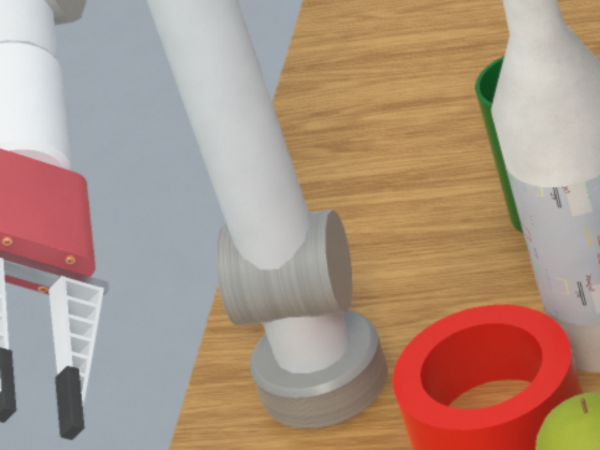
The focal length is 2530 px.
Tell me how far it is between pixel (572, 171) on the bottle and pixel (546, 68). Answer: 66 millimetres
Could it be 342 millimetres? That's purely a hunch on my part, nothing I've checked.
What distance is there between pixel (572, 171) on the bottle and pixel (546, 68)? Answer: 66 millimetres
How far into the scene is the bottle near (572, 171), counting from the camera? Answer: 1482 millimetres
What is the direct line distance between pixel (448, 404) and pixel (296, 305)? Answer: 120 millimetres
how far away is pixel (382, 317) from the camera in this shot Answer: 1677 millimetres
